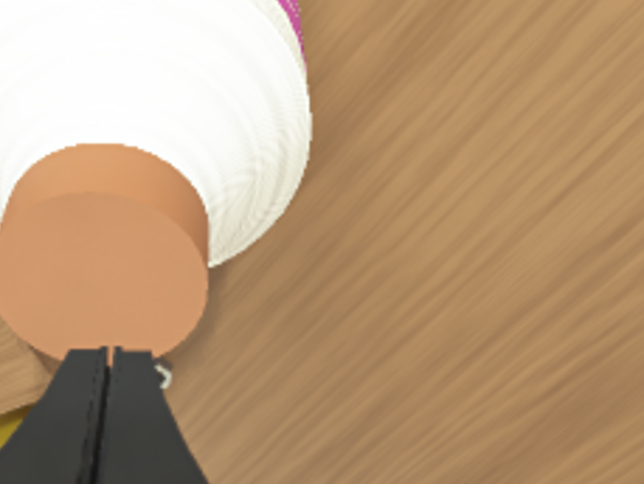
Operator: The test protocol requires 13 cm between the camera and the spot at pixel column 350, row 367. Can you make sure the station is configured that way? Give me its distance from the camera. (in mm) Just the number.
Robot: 338
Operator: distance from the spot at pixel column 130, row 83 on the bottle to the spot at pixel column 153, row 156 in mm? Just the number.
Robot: 13
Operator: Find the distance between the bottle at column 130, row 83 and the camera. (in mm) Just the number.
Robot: 152
